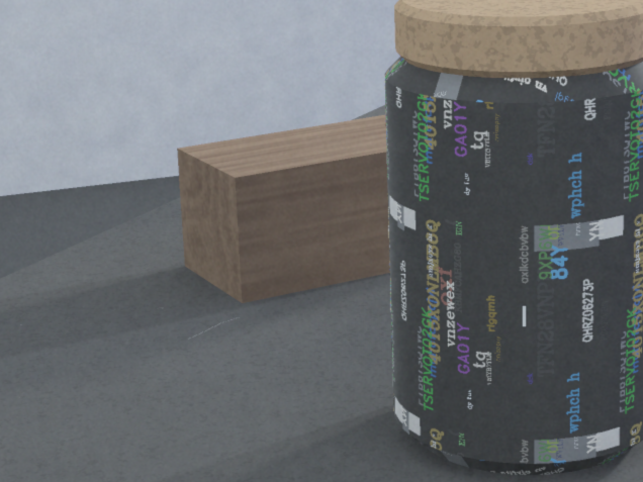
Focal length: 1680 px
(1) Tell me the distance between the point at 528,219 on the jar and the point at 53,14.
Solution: About 3789 millimetres
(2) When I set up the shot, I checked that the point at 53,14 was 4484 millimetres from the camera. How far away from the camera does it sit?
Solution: 4484 millimetres
